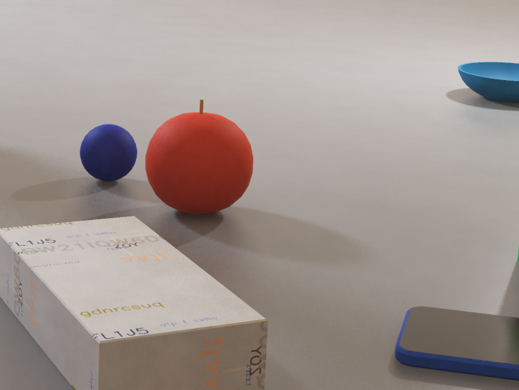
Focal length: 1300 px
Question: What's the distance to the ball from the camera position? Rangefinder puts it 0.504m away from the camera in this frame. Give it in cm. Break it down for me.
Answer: Distance ≈ 50.4 cm (given)
There's nothing to calculate: the depth is 50.4 cm.
